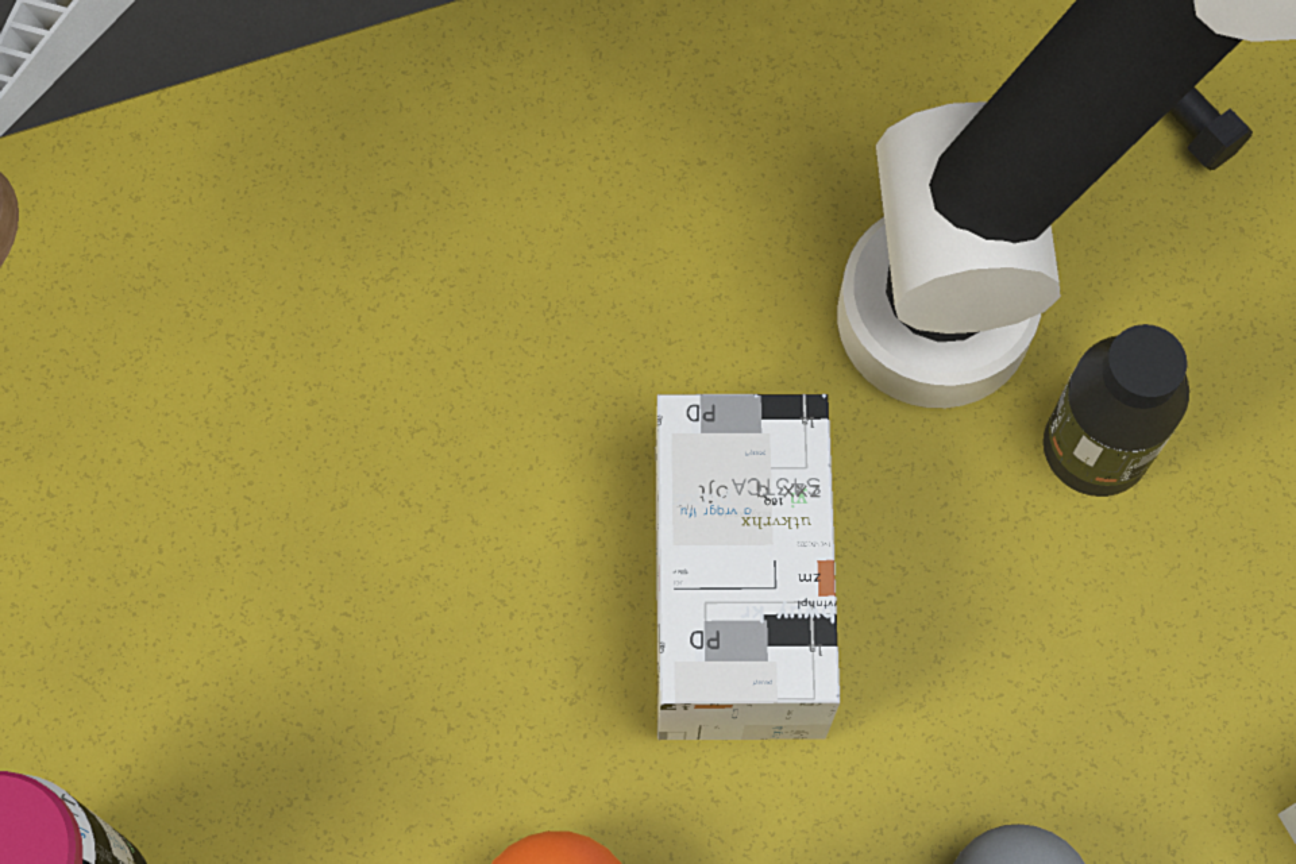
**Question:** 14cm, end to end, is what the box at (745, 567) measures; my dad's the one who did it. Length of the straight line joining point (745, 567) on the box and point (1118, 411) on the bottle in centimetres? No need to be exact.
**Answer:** 16cm

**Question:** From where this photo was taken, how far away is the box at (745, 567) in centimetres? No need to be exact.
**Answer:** 87cm

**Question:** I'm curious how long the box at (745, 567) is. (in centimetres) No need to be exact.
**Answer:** 14cm

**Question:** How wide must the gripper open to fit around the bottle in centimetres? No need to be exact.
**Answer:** 4cm

